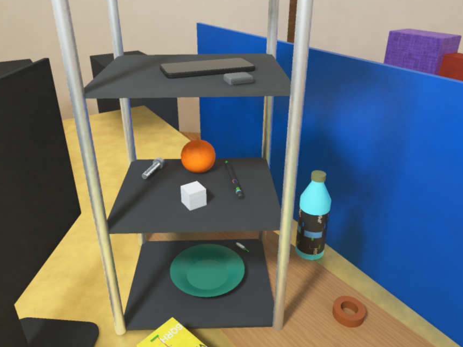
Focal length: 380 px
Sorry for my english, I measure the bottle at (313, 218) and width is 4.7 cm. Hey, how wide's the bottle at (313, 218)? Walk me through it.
Real size = 4.7 cm (from the question)
Answer: 4.7 cm
